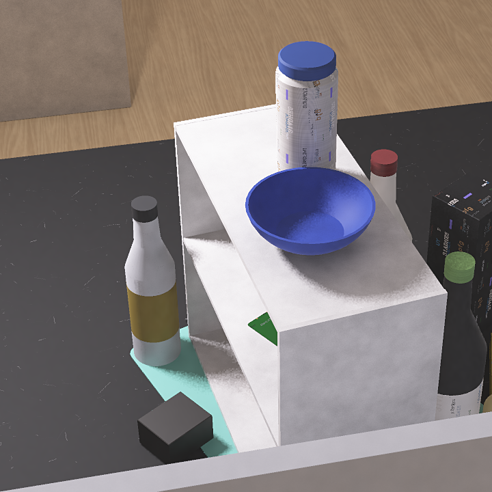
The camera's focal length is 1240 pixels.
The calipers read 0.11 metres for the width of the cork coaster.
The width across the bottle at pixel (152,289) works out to 0.06 metres.
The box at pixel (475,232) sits 1.47 metres from the camera.
